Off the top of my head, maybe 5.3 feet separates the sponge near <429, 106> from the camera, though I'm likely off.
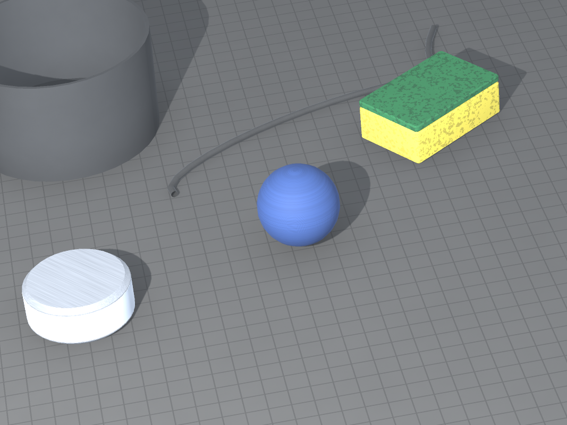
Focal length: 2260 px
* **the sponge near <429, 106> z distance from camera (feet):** 6.2
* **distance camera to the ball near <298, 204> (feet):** 5.8
